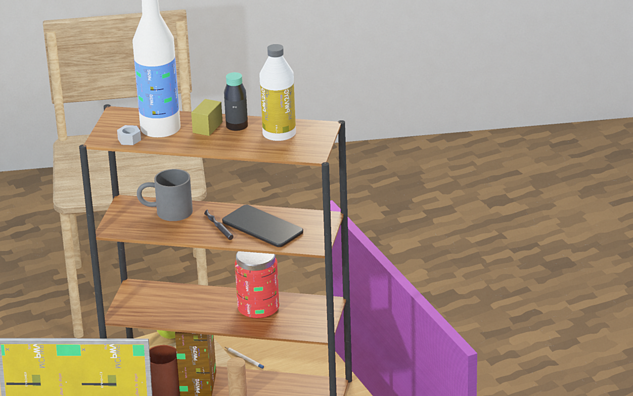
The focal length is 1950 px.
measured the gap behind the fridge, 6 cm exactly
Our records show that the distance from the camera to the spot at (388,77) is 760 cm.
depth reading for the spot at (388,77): 760 cm
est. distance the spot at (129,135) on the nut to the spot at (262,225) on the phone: 37 cm
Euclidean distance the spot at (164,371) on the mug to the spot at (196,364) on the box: 8 cm
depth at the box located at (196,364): 449 cm
